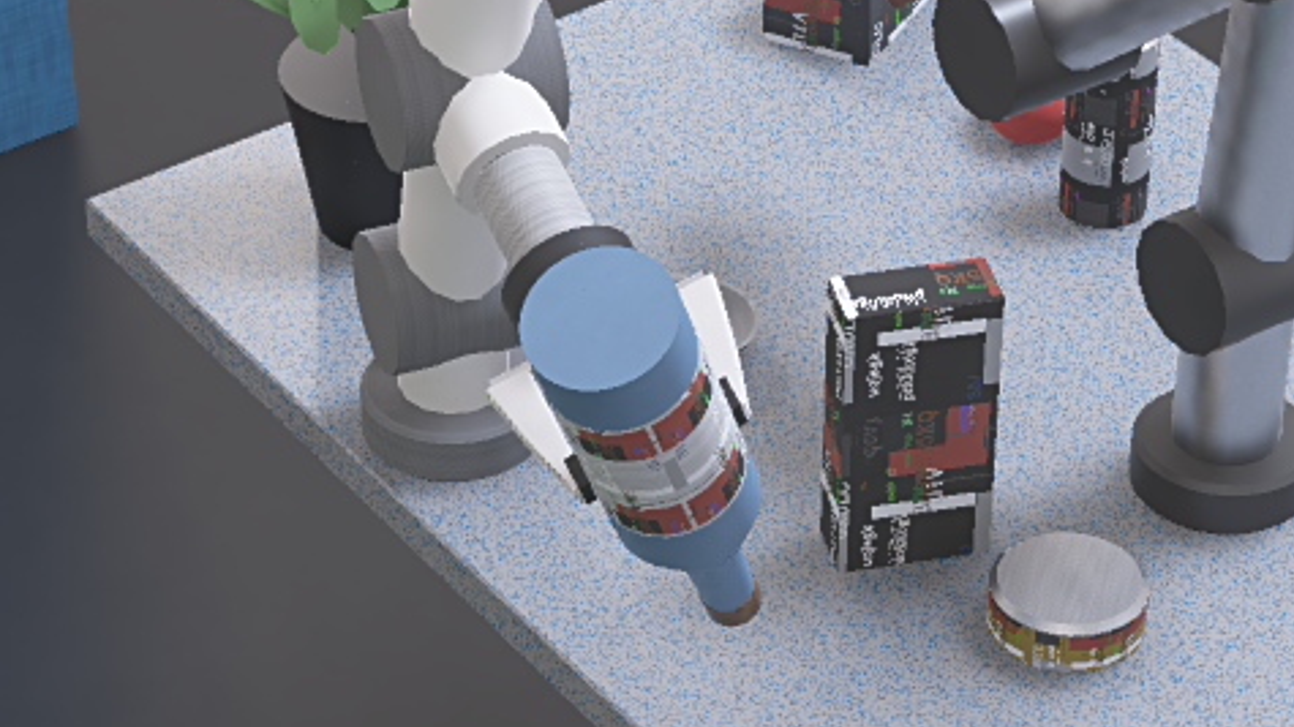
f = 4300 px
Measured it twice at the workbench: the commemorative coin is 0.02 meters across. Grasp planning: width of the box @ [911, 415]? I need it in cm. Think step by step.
Distance from the camera ≈ 230.7 cm
Edge pixels: (823, 412), (995, 417)
Apparent size = sqrt((995 - 823)^2 + (417 - 412)^2) = 172 px
Physical size = distance from the camera * apparent size / focal length = 230.7 * 172 / 4300 = 9.2 cm
